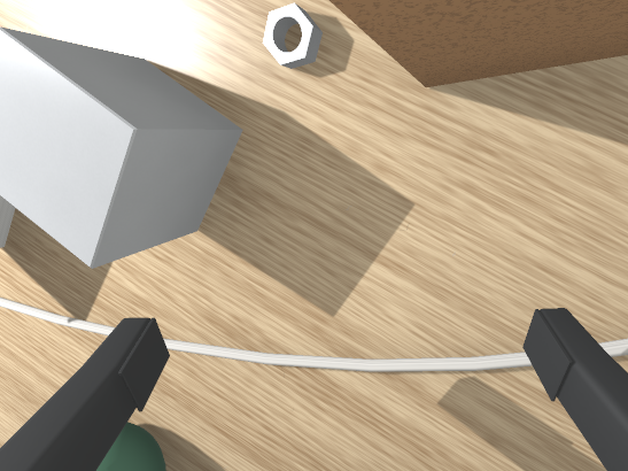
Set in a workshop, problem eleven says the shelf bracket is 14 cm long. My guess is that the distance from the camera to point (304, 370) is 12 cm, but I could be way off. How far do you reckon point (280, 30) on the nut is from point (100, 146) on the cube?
6.7 cm
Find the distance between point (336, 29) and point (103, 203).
9.1 cm
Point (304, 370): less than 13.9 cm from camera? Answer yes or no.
No
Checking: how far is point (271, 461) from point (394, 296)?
11.6 cm
